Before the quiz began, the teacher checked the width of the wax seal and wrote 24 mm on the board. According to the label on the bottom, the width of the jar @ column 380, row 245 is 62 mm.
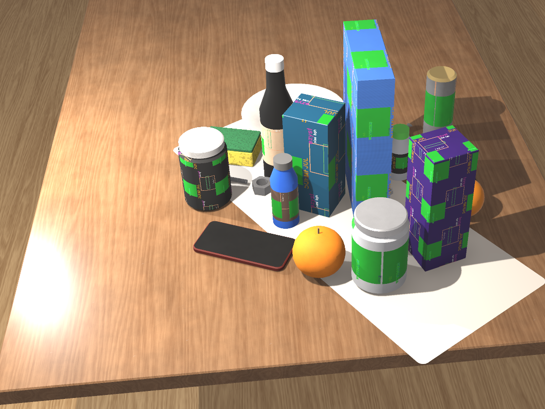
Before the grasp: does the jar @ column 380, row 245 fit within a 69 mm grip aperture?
Yes.
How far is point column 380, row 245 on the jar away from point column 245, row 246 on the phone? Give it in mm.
192 mm.
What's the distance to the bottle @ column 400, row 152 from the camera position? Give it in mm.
1102 mm.
